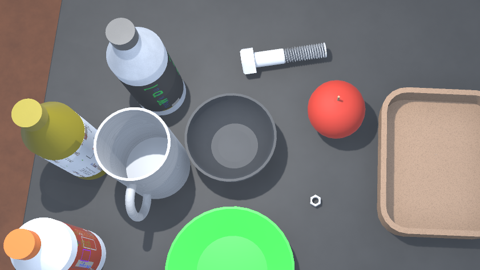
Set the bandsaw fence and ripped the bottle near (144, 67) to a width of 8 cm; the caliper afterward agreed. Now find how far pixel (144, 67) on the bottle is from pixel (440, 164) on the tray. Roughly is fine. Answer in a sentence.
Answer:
The 3D distance between pixel (440, 164) on the tray and pixel (144, 67) on the bottle comes to 50 cm.
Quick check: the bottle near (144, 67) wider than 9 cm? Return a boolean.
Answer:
false
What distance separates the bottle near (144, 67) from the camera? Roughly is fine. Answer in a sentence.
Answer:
The distance between the lens and the bottle near (144, 67) is 76 cm.
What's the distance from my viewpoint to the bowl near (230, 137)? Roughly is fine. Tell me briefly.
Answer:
The bowl near (230, 137) sits 90 cm from the camera.
